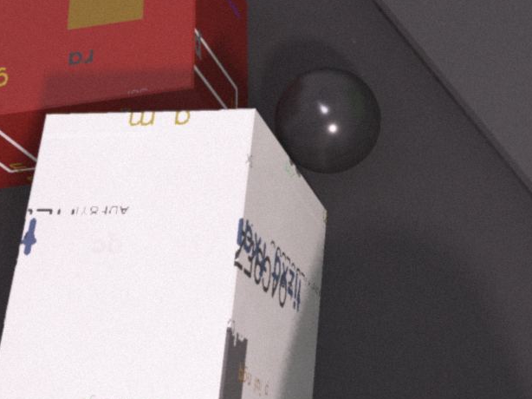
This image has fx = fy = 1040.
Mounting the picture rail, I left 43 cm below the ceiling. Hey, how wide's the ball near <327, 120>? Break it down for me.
Depth ≈ 38.1 cm
Endpoints: (275, 120), (380, 120)
Size in pixels = 380 − 275 = 105 px
Actual size = depth × size in pixels ÷ focal length = 38.1 × 105 ÷ 1040 = 3.8 cm
